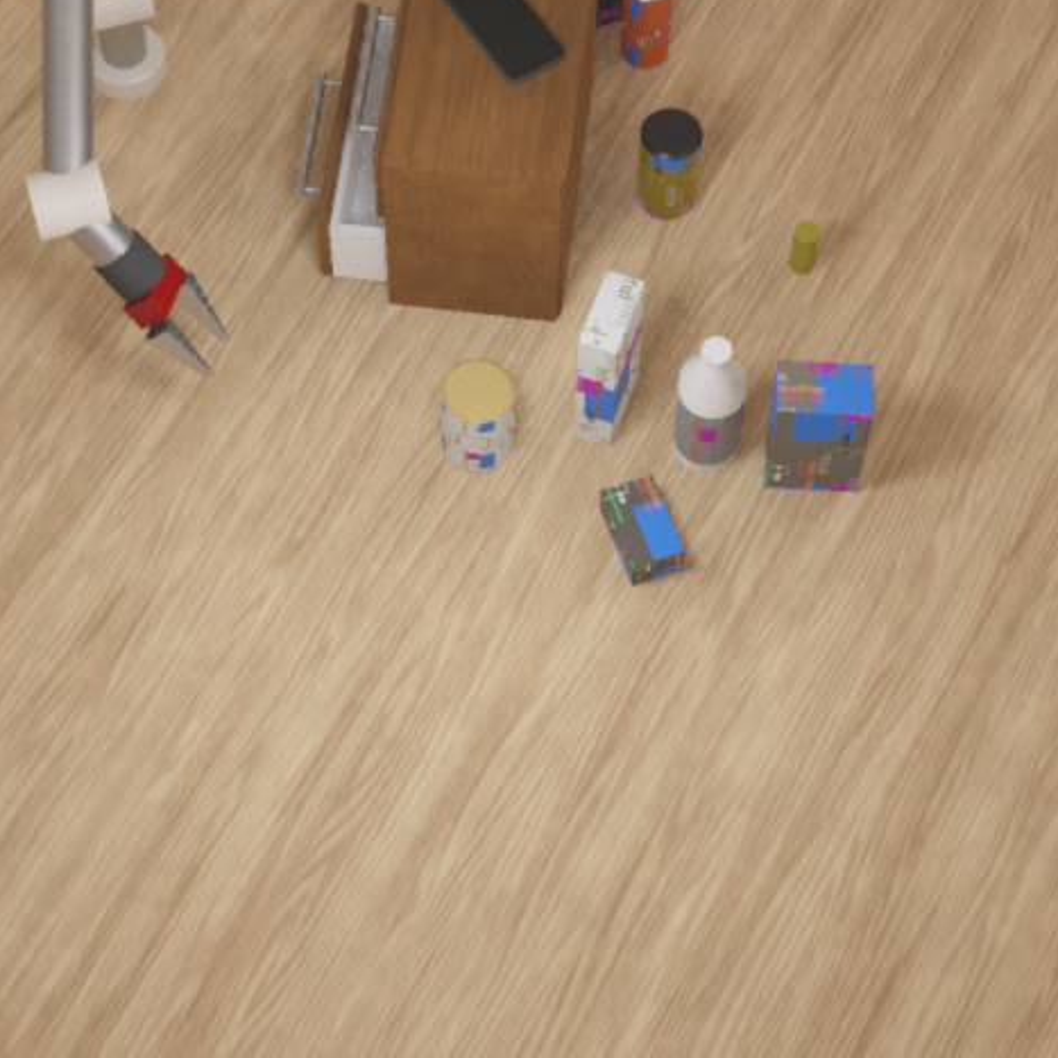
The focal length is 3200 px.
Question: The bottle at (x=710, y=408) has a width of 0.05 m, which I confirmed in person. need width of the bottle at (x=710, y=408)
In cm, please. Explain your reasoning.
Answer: Actual size ≈ 5.0 cm (given)
There's nothing to calculate: the width is 5.0 cm.
